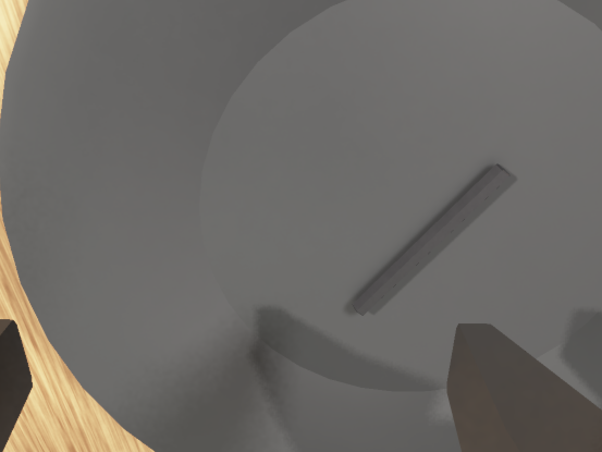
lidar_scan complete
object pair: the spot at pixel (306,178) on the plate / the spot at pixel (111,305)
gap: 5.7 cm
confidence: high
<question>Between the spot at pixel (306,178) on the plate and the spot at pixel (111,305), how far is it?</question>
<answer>5.7 cm</answer>
